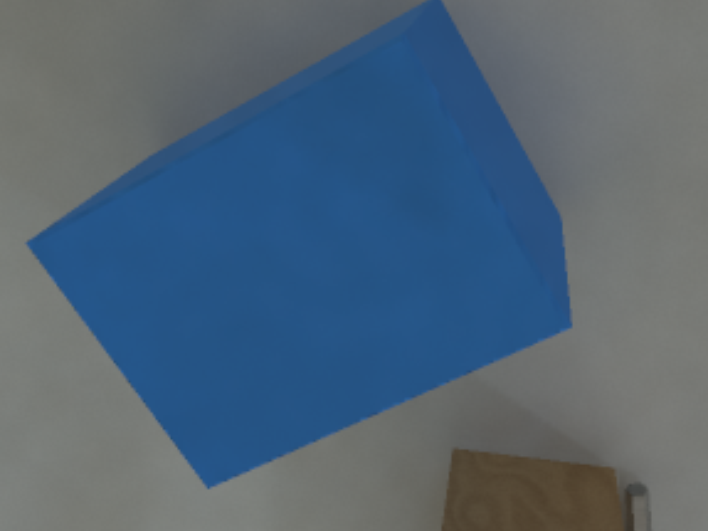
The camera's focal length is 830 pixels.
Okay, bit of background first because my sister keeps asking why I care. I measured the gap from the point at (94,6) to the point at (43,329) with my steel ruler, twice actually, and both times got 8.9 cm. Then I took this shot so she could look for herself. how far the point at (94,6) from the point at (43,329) 8.9 cm
